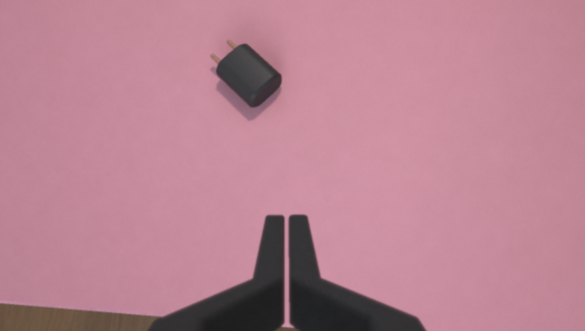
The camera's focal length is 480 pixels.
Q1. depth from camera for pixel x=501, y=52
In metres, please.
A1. 0.404 metres.

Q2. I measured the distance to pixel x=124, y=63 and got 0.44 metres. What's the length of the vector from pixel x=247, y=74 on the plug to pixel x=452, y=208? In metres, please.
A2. 0.196 metres.

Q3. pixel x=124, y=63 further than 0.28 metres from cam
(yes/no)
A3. Yes.

